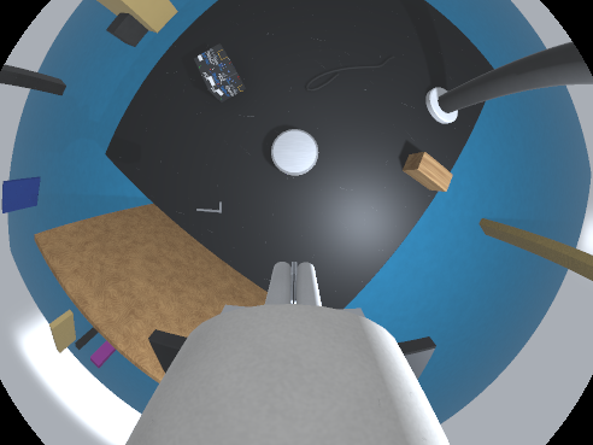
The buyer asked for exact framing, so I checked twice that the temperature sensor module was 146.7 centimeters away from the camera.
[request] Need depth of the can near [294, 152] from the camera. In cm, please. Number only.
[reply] 35.3
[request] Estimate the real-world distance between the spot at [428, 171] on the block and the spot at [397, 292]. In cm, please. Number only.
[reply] 103.7
